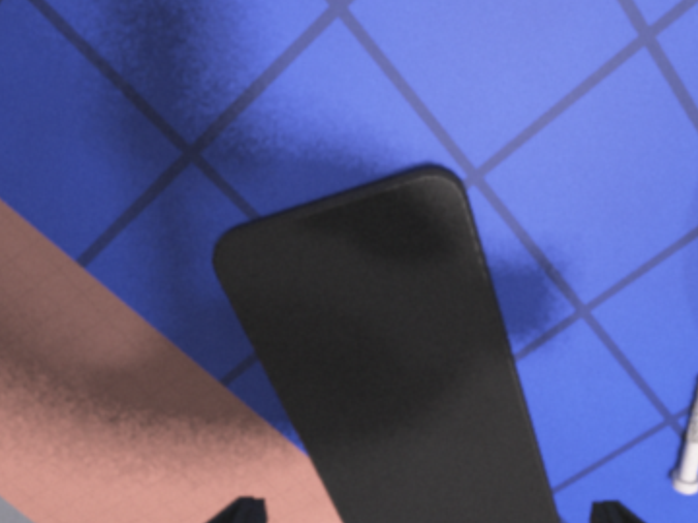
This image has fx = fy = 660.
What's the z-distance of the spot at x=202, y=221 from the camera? Approx. 19.8 cm.
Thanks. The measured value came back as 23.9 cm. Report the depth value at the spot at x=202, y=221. 23.9 cm.
